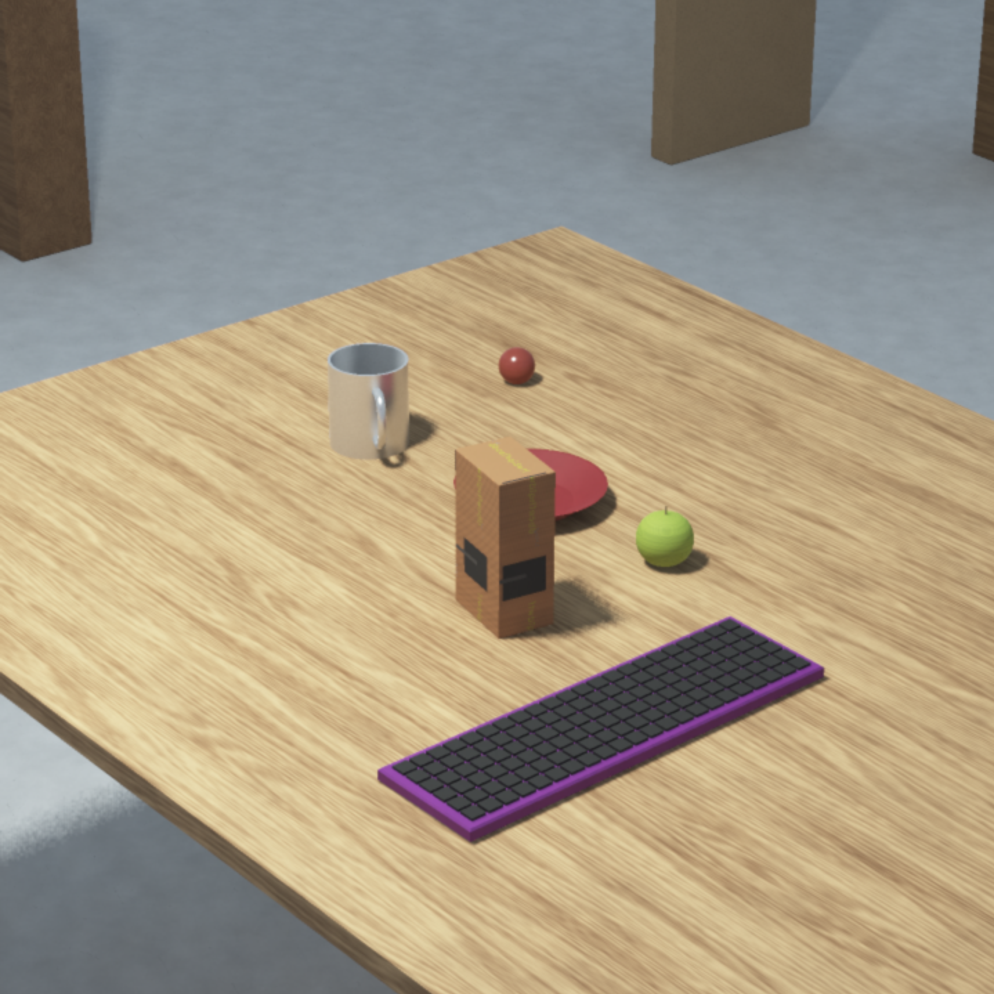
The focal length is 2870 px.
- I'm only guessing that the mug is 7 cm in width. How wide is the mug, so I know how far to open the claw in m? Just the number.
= 0.08
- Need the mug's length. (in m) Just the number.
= 0.13
